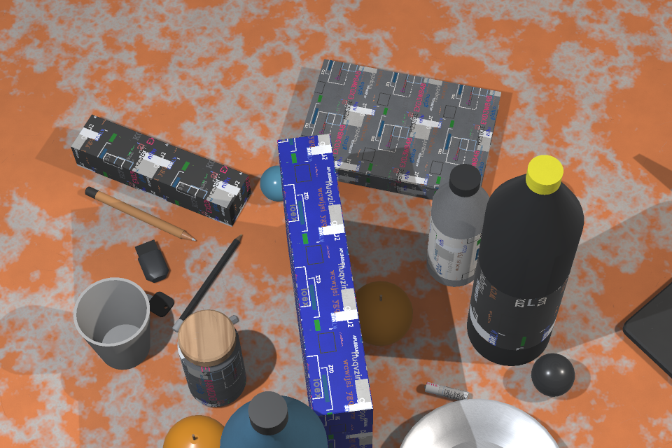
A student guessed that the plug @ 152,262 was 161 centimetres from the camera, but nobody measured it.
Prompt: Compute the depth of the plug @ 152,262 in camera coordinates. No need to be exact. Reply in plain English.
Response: In camera coordinates, the plug @ 152,262 has a depth of 139 centimetres.

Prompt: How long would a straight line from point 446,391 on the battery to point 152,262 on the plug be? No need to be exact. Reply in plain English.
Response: The distance from point 446,391 on the battery to point 152,262 on the plug is 34 centimetres.

